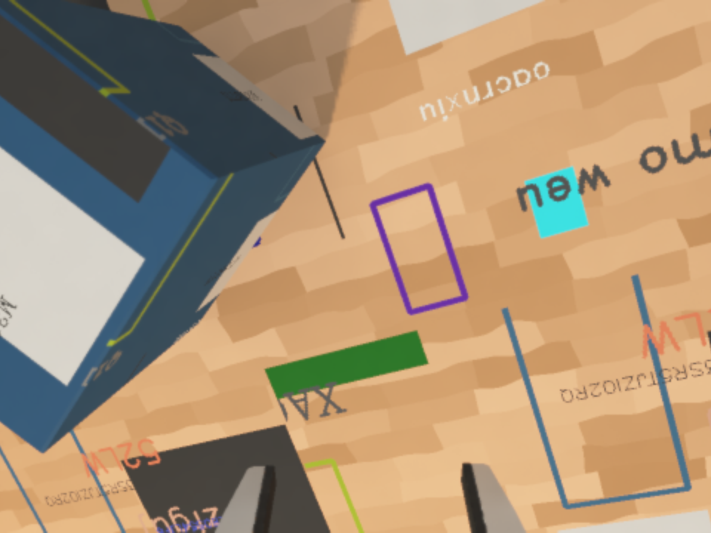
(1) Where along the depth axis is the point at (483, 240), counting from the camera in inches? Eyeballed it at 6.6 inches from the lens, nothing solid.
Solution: About 7.4 inches
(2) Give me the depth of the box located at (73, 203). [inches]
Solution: About 4.6 inches
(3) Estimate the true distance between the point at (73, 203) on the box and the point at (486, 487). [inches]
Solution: About 4.1 inches
